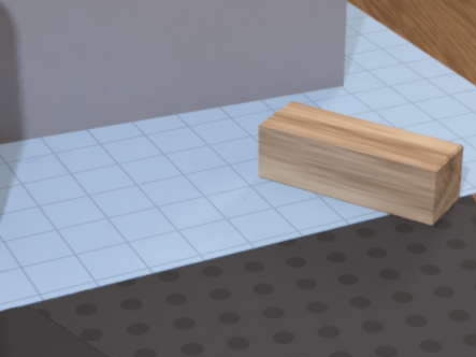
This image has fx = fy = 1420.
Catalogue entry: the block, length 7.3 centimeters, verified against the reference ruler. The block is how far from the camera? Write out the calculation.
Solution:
Real size = 7.3 cm, as given
Edges: (259, 137), (459, 188)
Apparent size = √((459 - 259)² + (188 - 137)²) = 206 px
Depth = focal length · real size / apparent size = 1420 · 7.3 / 206 = 50.3 cm
